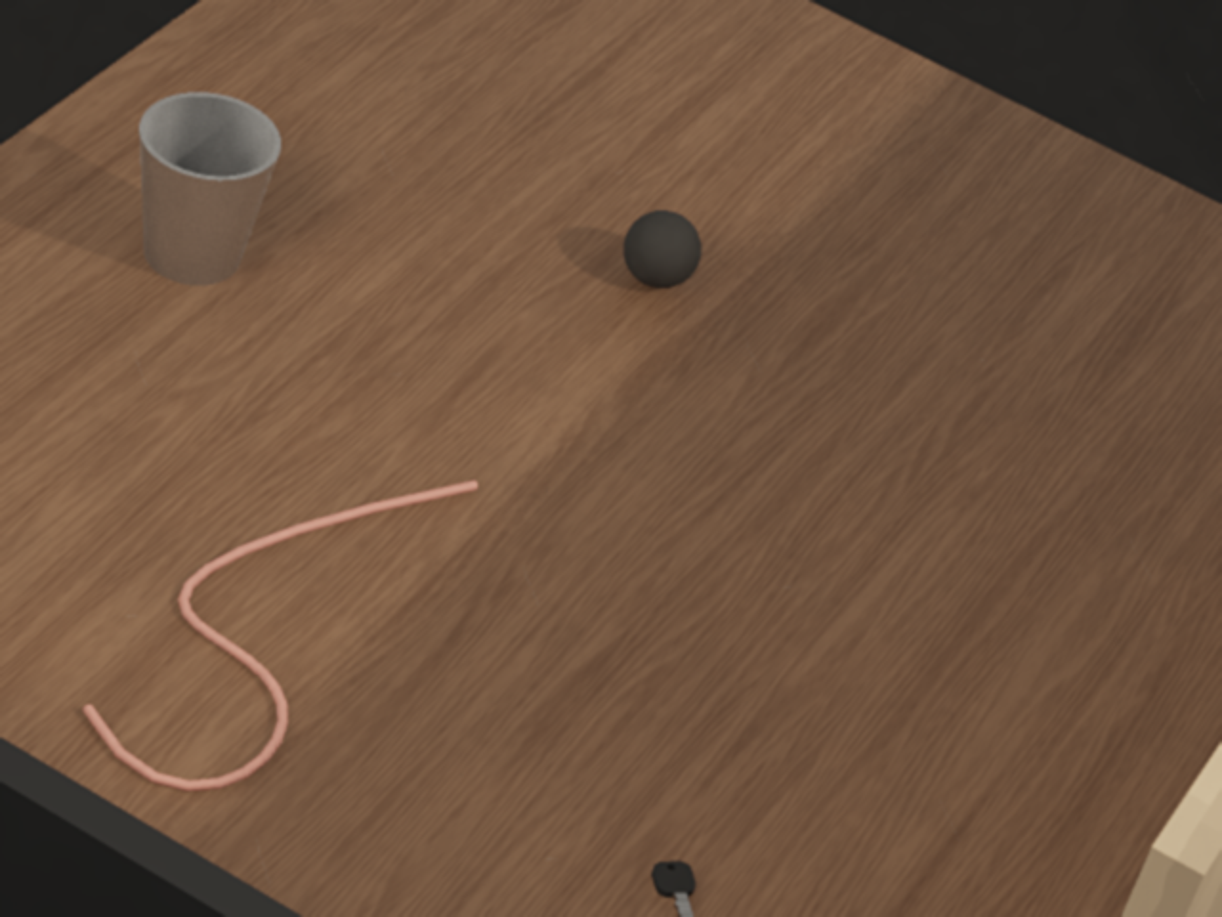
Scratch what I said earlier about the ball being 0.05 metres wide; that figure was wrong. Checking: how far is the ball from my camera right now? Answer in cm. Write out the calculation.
Real size ≈ 4.1 cm
Opposite edges: (623, 249), (699, 249)
Size in pixels = 699 - 623 = 76 px
Focal length ≈ 3650 px
Distance from the camera = focal length · real size / size in pixels = 3650 · 4.1 / 76 = 196.9 cm
